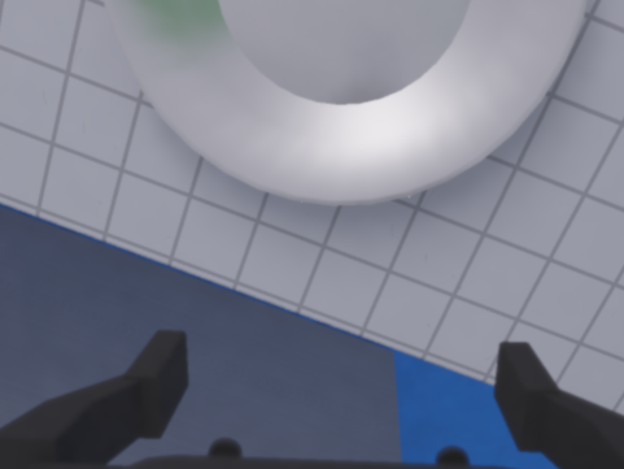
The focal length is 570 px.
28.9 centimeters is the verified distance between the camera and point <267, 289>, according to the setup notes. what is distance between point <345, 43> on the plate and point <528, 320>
16 centimeters
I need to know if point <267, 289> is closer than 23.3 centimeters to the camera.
nope
